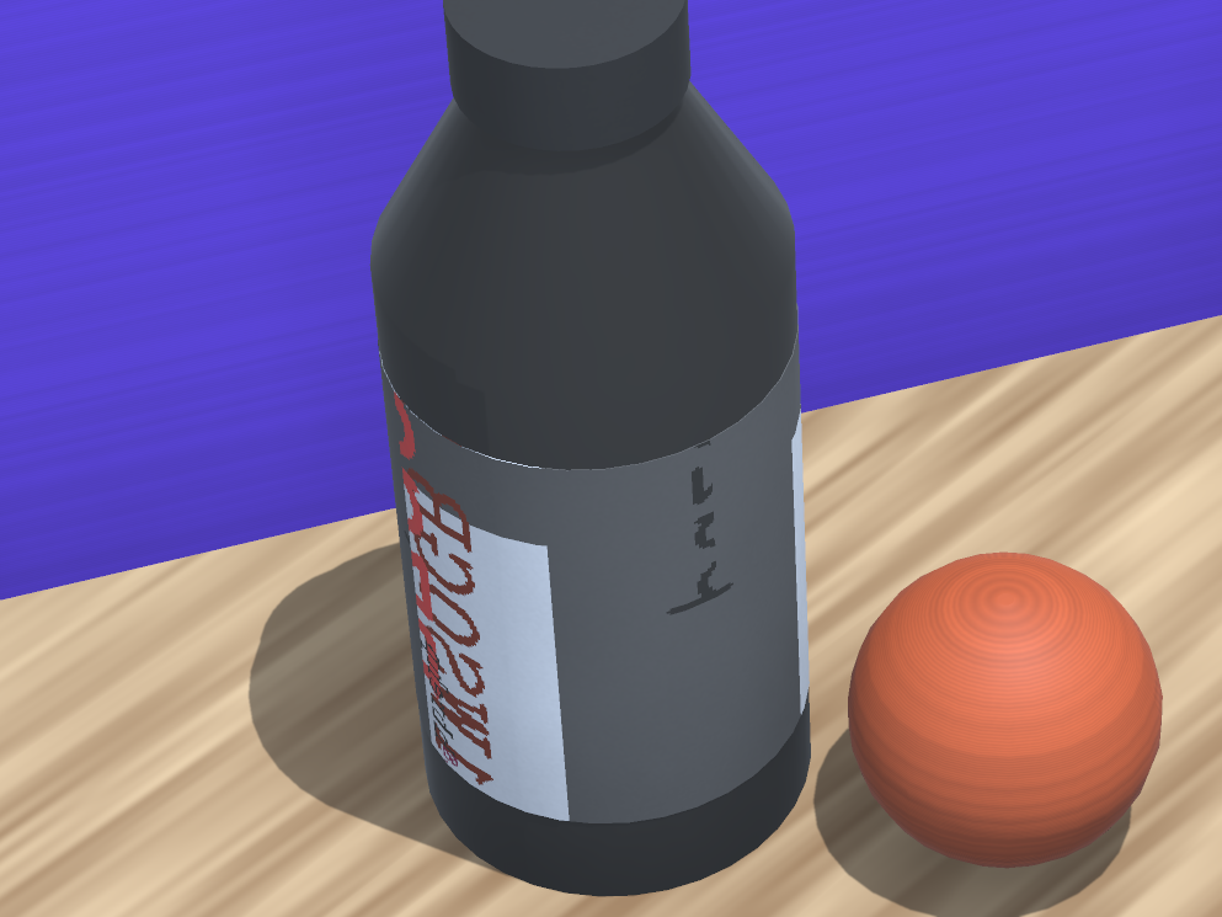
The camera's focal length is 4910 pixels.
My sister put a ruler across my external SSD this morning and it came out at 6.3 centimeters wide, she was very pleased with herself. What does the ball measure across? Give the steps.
Distance ≈ 66.1 cm
Endpoints: (848, 710), (1161, 710)
Apparent size = 1161 - 848 = 313 px
Real size = distance * apparent size / focal length = 66.1 * 313 / 4910 = 4.2 cm
